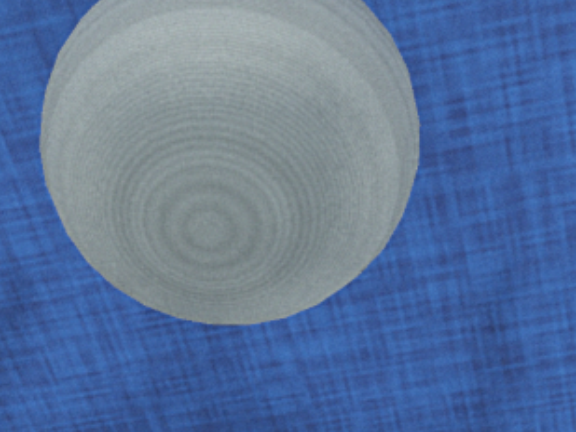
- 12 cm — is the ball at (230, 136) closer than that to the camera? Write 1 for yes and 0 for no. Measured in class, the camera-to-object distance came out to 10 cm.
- 1
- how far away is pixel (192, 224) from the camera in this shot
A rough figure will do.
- 10 cm
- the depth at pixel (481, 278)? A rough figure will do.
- 17 cm
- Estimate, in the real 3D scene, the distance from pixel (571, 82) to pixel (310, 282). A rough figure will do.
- 7 cm
